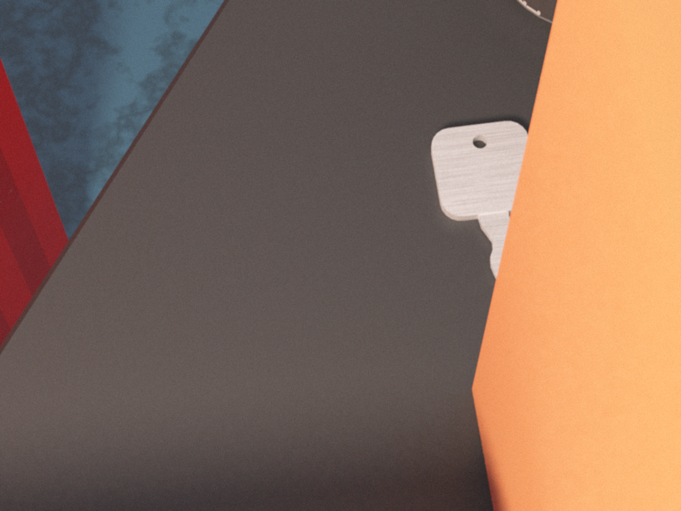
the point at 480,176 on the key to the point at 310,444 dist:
0.086m
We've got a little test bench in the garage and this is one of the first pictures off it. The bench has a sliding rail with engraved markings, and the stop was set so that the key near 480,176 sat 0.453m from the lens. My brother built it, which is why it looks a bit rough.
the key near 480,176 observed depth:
0.453m
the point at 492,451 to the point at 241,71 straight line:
0.132m
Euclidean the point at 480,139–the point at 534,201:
0.158m
